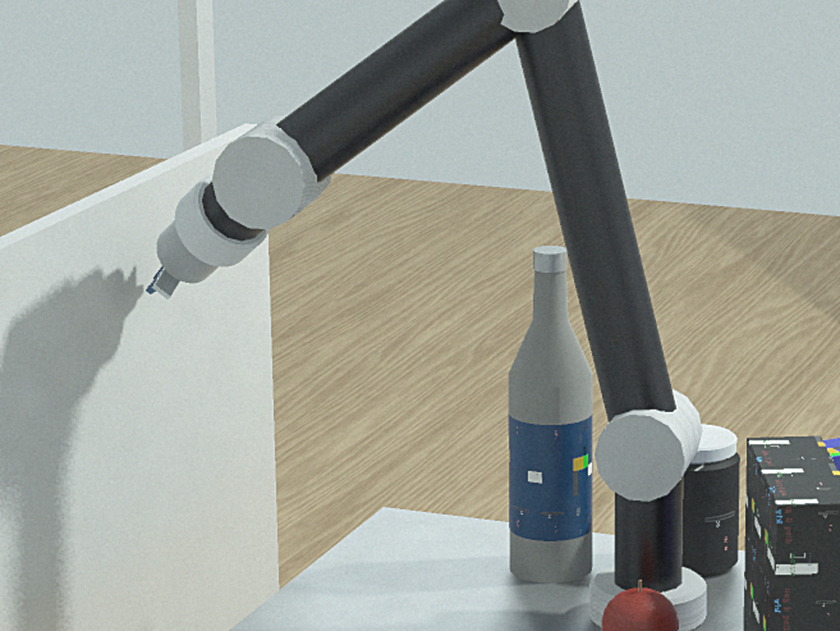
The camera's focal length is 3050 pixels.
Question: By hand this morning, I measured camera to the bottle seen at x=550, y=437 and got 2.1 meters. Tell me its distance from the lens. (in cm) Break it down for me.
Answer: Depth ≈ 210.0 cm, as given
No estimate is needed, so the answer is 210.0 cm.
